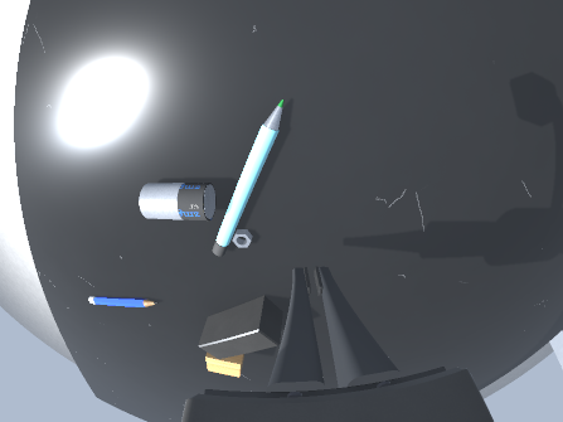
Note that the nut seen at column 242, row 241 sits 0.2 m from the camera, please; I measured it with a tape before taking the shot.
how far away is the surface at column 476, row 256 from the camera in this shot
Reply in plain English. 0.196 m from the camera.
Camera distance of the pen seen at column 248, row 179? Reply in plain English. The depth is 0.163 m.
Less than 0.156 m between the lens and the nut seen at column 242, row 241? no
